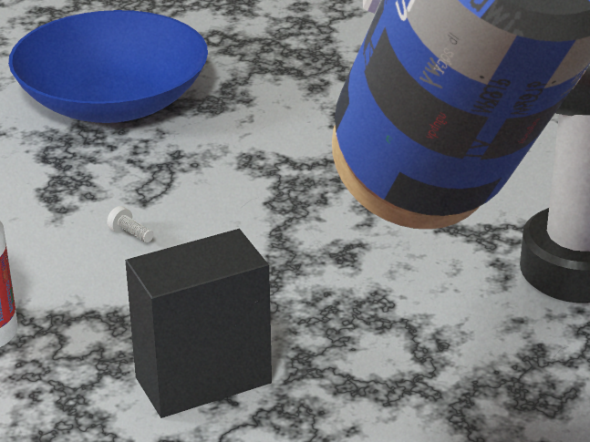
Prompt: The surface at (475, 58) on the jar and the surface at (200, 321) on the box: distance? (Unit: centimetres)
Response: 46.5 centimeters

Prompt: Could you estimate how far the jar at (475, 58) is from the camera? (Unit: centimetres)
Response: 49 centimeters

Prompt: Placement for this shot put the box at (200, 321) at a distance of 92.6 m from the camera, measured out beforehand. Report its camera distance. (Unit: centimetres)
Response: Roughly 92.6 centimeters. The 92.6 m figure must have the wrong number or unit.

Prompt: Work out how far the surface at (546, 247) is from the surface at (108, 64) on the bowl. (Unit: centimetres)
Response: 46.3 centimeters

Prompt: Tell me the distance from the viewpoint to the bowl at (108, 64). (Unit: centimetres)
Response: 132.4 centimeters

